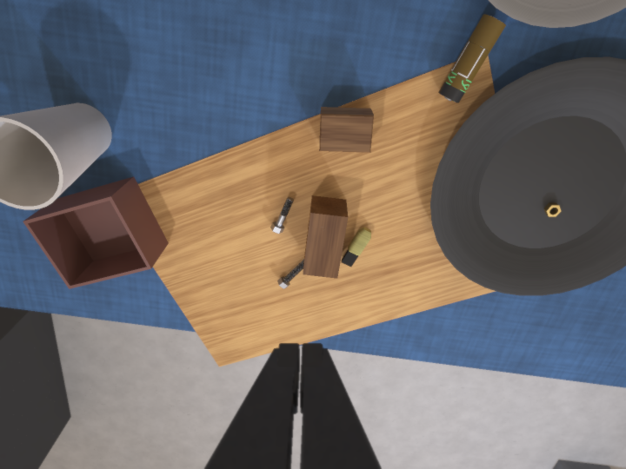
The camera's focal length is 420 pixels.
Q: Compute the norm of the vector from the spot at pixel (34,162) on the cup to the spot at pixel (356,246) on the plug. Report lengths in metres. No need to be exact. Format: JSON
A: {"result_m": 0.32}
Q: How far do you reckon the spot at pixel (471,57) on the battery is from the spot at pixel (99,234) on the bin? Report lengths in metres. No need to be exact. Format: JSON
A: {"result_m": 0.42}
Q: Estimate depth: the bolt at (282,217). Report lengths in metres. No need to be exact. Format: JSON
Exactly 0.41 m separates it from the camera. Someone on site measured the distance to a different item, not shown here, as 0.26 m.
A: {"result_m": 0.41}
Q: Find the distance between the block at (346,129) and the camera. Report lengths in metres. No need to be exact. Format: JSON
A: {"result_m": 0.35}
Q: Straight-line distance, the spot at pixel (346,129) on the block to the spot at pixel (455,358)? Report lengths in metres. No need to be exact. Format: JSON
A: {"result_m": 0.31}
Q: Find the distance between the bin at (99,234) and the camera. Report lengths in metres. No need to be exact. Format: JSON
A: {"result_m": 0.43}
